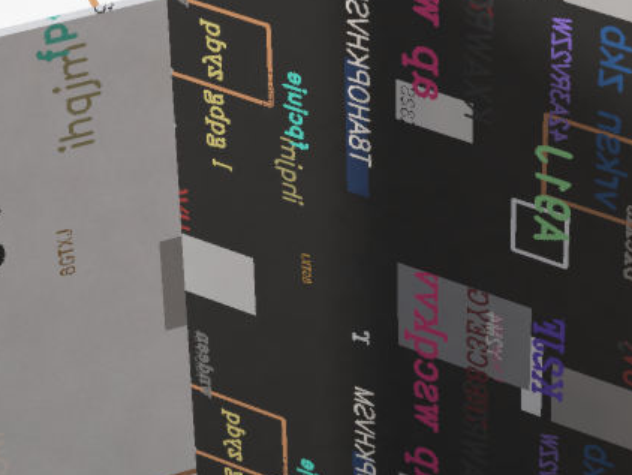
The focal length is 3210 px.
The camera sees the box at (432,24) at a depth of 55.4 centimetres.
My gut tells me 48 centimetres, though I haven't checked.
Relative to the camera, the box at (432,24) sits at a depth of 55.4 centimetres.
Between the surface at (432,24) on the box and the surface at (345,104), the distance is 3 centimetres.
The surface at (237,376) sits 63.6 centimetres from the camera.
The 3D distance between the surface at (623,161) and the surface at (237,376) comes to 11.7 centimetres.
